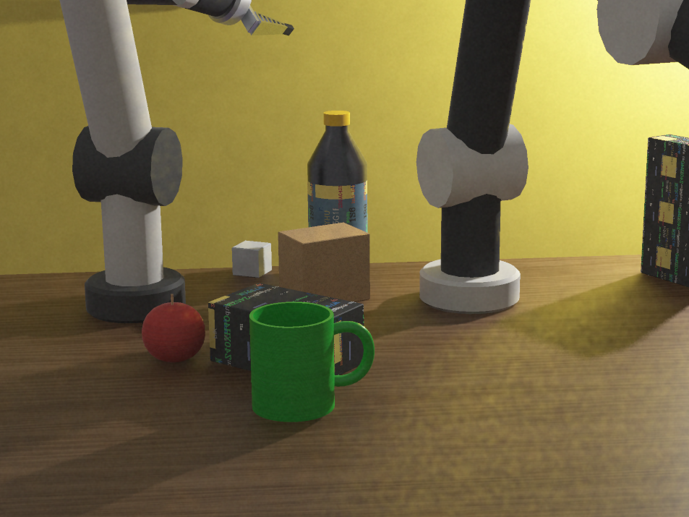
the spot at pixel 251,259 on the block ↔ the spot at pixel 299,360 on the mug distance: 17.4 inches.
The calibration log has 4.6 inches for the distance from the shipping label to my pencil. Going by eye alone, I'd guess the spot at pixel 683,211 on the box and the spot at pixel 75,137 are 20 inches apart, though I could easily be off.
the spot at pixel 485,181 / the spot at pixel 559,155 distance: 23.6 inches.
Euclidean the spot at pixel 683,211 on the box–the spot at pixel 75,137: 34.4 inches.
